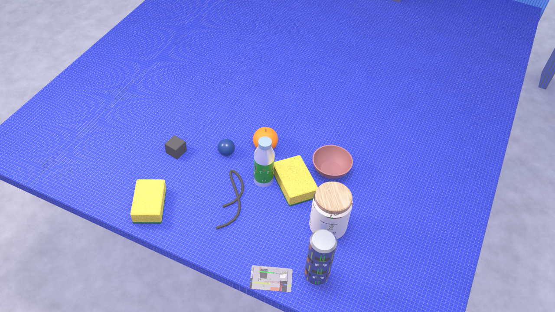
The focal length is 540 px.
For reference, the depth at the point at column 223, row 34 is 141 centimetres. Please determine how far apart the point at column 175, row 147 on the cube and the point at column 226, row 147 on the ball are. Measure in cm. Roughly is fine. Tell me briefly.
It comes to 10 centimetres.

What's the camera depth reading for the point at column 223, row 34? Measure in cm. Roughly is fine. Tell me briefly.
The depth is 141 centimetres.

